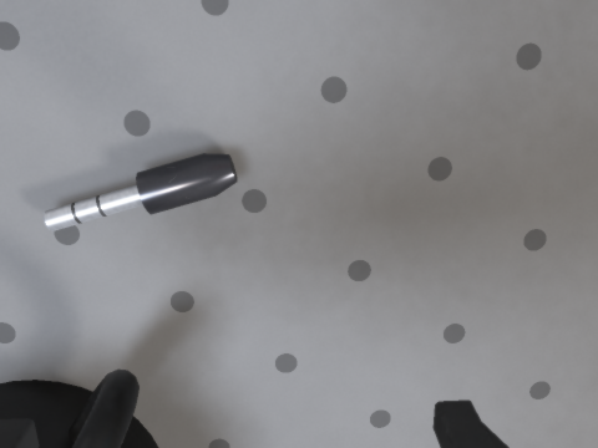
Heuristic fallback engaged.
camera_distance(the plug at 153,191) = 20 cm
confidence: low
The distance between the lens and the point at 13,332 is 18 cm.
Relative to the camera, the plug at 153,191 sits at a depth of 16 cm.
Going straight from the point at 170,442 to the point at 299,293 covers 7 cm.
